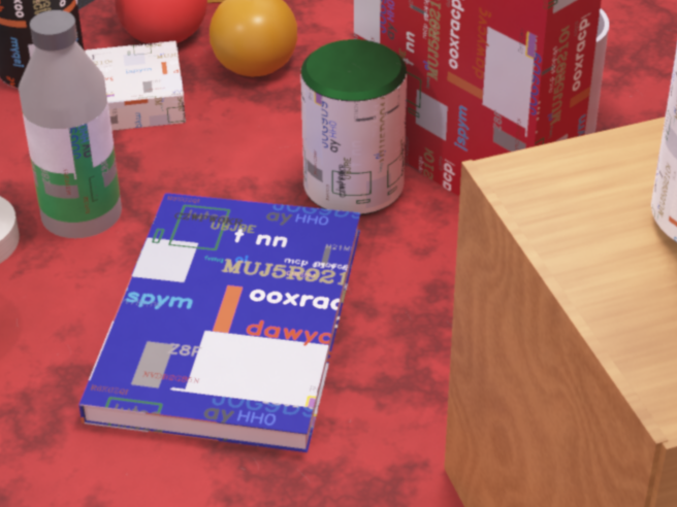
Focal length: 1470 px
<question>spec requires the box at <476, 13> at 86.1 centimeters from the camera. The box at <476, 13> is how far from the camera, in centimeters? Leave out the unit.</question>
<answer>97.6</answer>
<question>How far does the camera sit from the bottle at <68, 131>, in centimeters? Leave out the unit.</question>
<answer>99.1</answer>
